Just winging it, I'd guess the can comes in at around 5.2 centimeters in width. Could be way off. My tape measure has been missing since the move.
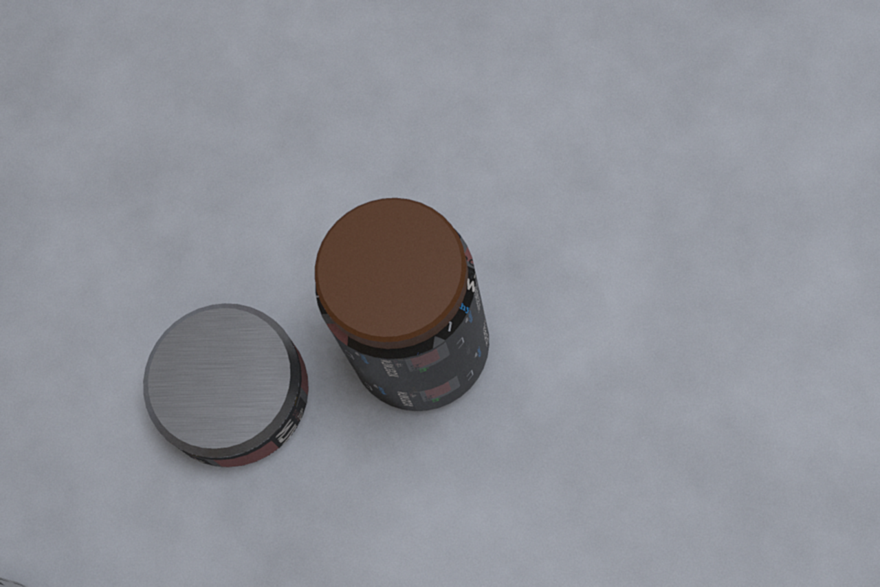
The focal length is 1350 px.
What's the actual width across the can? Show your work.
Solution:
Distance ≈ 72.4 cm
Edge pixels: (168, 327), (283, 443)
Apparent size = √((283 − 168)² + (443 − 327)²) = 163 px
Actual size = distance × apparent size ÷ focal length = 72.4 × 163 ÷ 1350 = 8.7 cm
